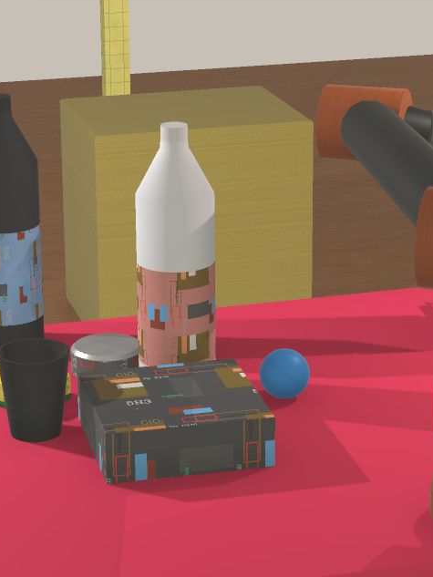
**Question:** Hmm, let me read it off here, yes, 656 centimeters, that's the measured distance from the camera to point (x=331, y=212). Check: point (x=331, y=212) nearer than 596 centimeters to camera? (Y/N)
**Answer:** N.

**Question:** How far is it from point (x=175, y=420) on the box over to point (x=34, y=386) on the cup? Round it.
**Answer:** Approximately 22 centimeters.

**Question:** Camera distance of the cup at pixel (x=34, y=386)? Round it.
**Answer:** Approximately 254 centimeters.

